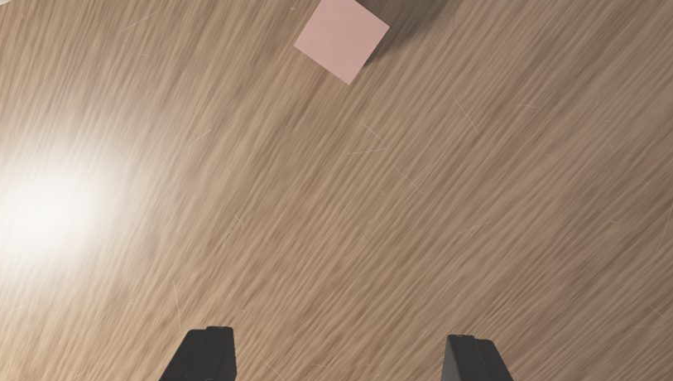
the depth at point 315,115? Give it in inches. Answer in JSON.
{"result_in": 14.5}
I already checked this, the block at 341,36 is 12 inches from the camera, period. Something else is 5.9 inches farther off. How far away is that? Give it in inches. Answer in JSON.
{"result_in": 17.9}
